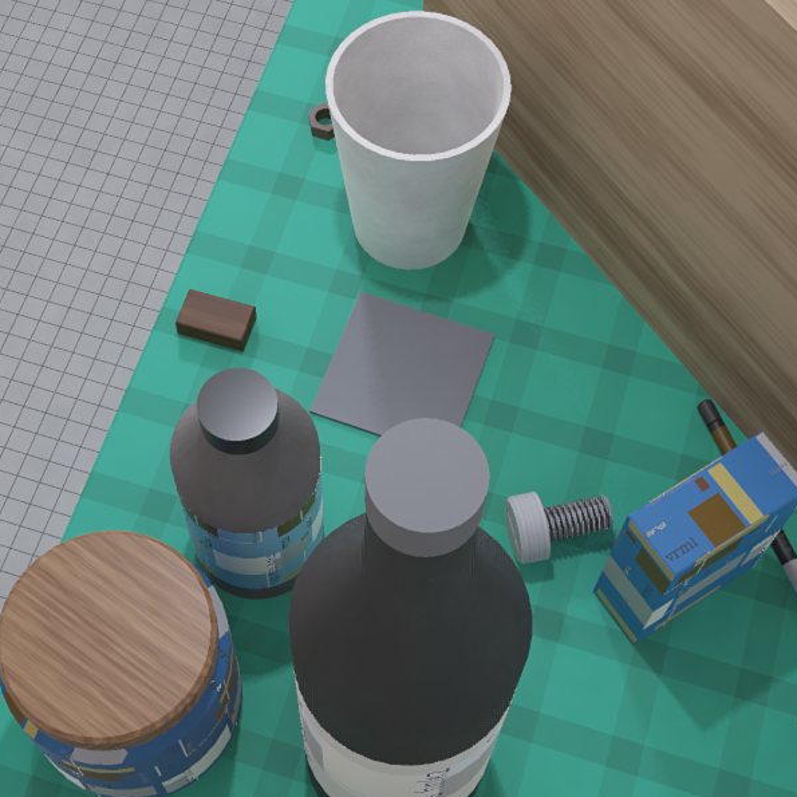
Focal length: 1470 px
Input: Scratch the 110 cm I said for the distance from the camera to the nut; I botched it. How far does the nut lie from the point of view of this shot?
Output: ~76 cm
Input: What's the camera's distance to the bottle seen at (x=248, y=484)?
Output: ~56 cm
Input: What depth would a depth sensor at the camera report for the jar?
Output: ~54 cm
